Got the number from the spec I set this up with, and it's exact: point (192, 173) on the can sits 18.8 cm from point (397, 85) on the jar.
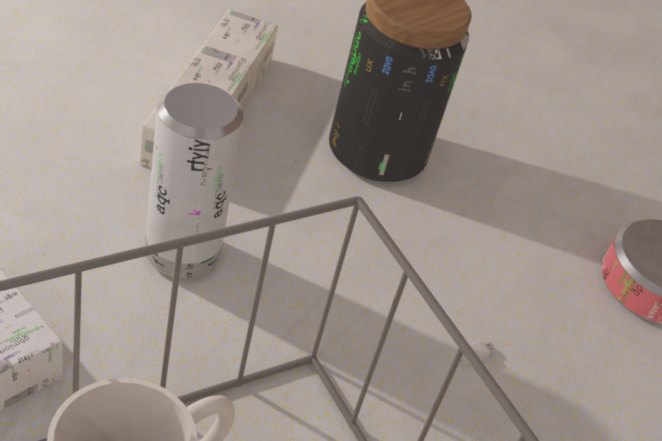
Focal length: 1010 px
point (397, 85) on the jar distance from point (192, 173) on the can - 18.8 cm
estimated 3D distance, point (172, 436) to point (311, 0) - 54.8 cm
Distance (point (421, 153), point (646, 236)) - 18.2 cm
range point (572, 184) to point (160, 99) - 38.9 cm
